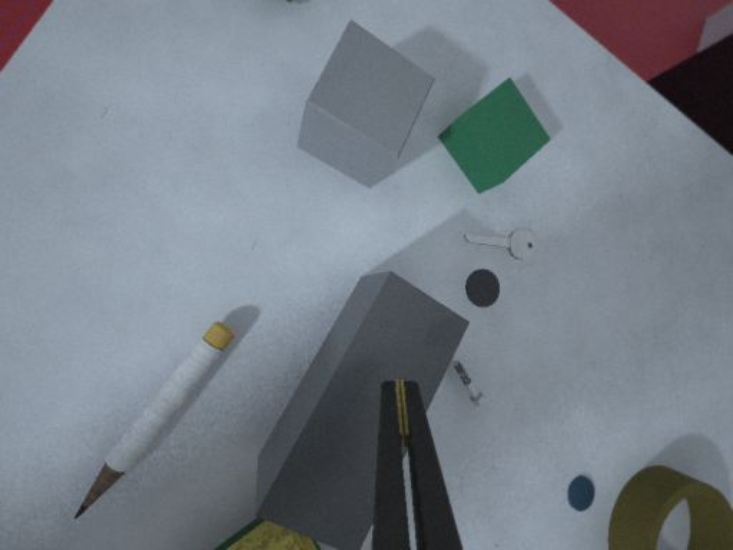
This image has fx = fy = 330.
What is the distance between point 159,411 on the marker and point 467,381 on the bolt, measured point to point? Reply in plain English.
As the crow flies, point 159,411 on the marker to point 467,381 on the bolt is 16cm.
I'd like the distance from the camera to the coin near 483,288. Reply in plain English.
Relative to the camera, the coin near 483,288 sits at a depth of 20.9cm.
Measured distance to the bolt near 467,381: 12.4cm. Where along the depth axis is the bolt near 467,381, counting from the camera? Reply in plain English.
The depth at the bolt near 467,381 is 12.4cm.
